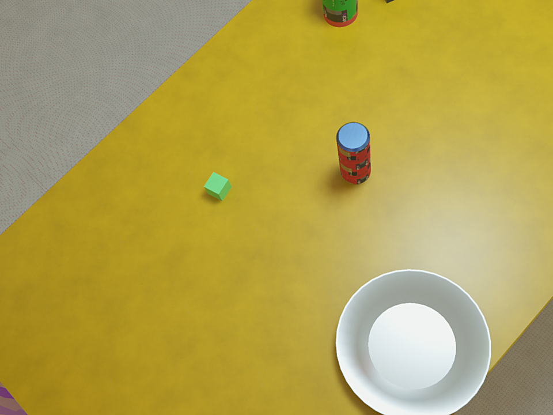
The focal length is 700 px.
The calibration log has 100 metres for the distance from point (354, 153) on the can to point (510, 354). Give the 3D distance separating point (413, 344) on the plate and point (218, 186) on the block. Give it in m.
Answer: 0.419 metres
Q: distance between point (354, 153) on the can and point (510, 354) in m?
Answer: That 100 metres doesn't fit this picture. I'd estimate 1.105 metres.
